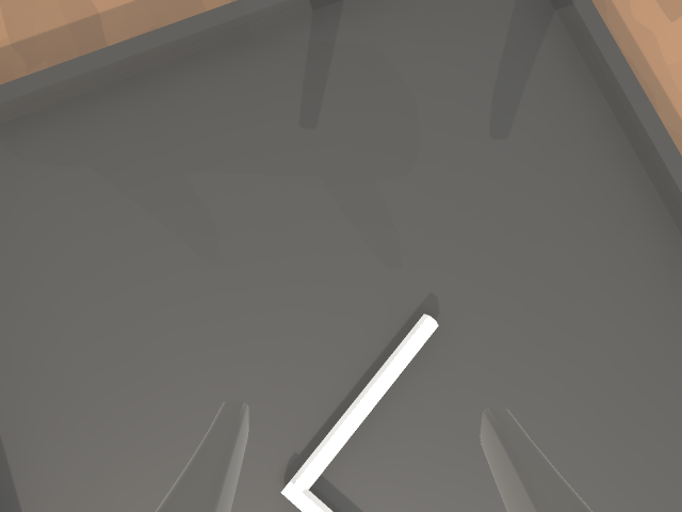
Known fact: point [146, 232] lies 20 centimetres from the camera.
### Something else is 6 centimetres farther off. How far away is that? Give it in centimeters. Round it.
26 centimetres

